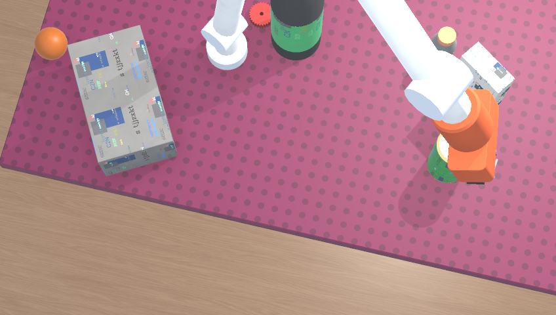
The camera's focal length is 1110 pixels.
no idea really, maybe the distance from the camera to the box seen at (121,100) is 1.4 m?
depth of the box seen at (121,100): 1.83 m
